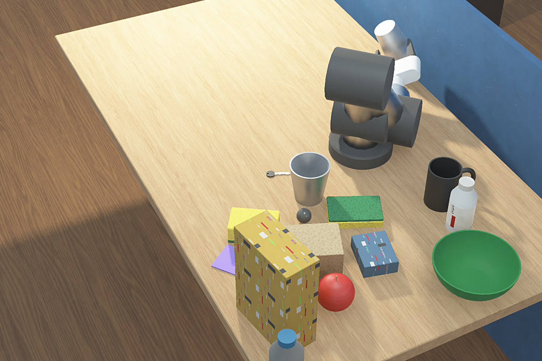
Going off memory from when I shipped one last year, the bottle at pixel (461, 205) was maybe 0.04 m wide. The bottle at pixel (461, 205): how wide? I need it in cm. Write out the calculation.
Depth ≈ 180.4 cm
Edges: (449, 202), (475, 207)
Size in pixels = √((475 - 449)² + (207 - 202)²) = 26 px
Focal length ≈ 930 px
Physical size = depth · size in pixels / focal length = 180.4 · 26 / 930 = 5.0 cm
